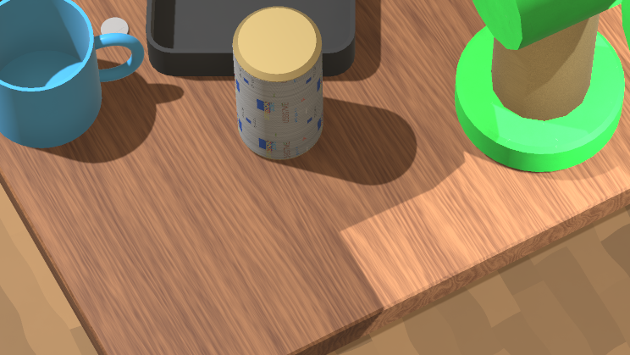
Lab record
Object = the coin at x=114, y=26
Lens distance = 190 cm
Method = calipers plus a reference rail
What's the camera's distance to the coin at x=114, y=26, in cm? The scene depth at the coin at x=114, y=26 is 190 cm.
